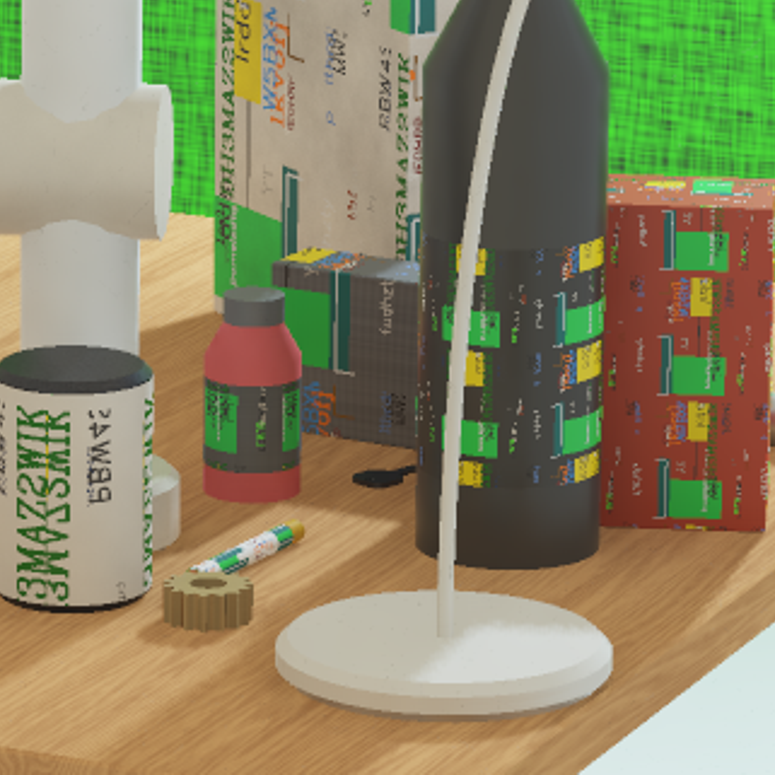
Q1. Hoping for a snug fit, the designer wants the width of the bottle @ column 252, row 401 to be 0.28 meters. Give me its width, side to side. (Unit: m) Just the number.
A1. 0.05

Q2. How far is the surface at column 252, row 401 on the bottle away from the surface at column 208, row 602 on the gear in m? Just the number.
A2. 0.22

